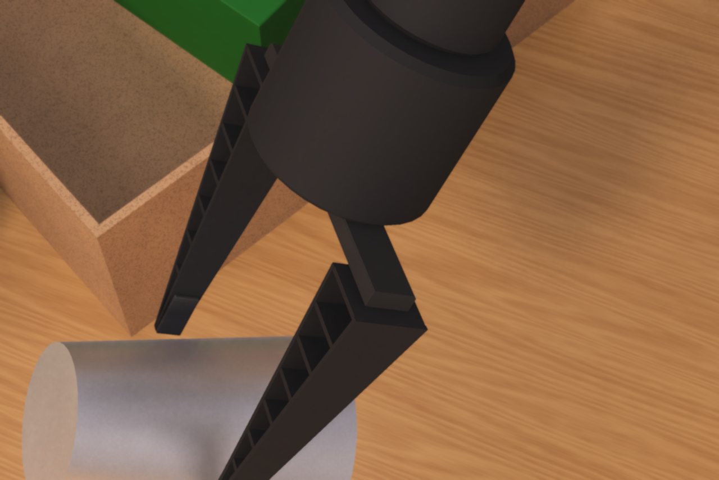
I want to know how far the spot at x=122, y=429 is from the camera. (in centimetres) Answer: about 46.6 centimetres
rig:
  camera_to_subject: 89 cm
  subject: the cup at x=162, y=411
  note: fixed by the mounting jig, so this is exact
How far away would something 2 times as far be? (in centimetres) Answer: 178 centimetres
